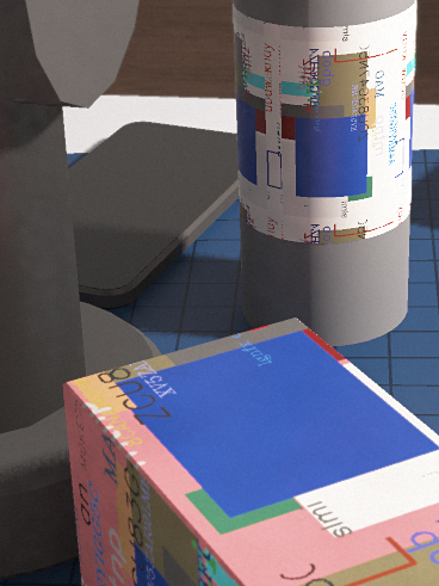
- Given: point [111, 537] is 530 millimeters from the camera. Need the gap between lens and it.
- 530 millimeters.
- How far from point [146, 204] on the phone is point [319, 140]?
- About 182 millimeters.
